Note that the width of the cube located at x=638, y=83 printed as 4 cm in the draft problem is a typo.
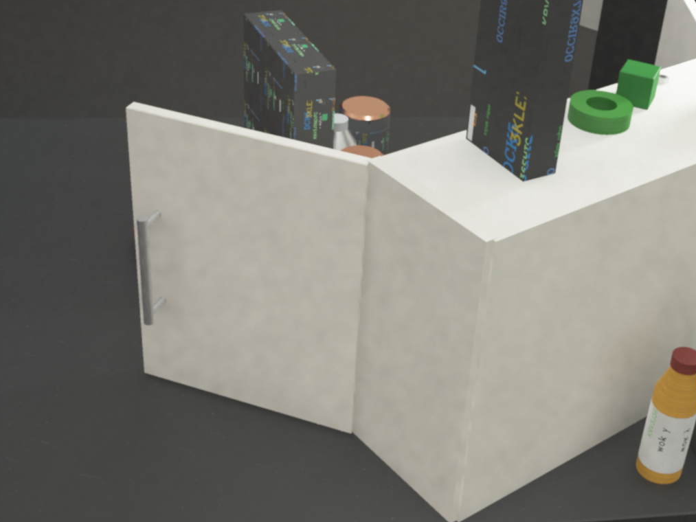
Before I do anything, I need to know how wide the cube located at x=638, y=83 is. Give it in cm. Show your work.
Distance ≈ 120.1 cm
Edge pixels: (618, 80), (656, 89)
Size in the image = √((656 − 618)² + (89 − 80)²) = 39 px
Focal length ≈ 1150 px
Physical size = distance × size in the image / focal length = 120.1 × 39 / 1150 = 4.1 cm
